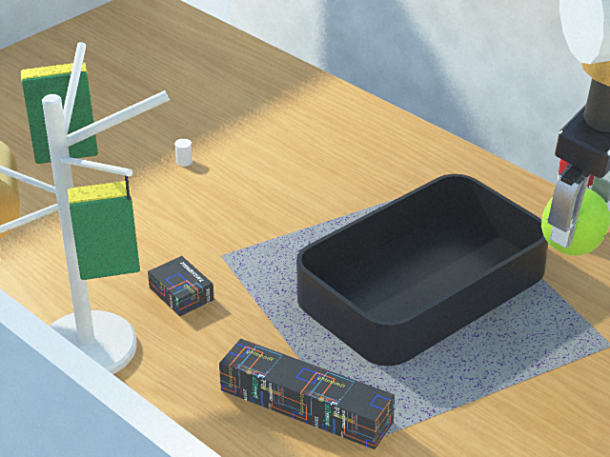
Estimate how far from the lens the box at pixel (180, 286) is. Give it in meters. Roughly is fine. Estimated at 1.6m.
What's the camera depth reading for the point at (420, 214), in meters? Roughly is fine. It's about 1.7m away.
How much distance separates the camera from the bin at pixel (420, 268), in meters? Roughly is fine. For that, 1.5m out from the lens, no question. It's 1.5m, as stated.
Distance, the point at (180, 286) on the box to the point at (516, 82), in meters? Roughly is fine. 0.6m
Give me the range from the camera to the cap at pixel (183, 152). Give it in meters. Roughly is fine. 1.7m.
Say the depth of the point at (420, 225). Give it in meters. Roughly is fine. It's 1.6m away.
